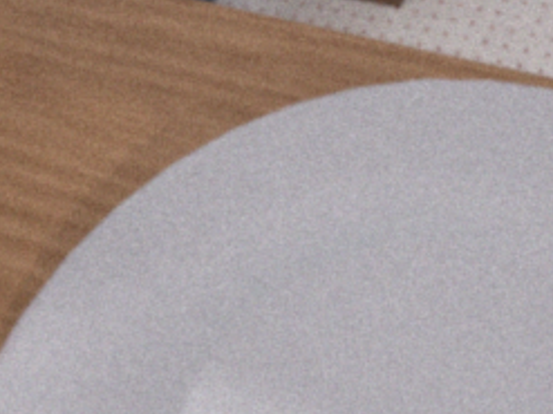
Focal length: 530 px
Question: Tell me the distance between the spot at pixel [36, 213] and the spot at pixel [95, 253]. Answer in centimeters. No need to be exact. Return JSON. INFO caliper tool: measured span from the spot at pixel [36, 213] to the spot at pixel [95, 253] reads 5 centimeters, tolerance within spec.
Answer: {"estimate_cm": 5}

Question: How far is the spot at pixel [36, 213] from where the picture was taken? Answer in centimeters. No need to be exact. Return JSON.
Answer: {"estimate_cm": 21}

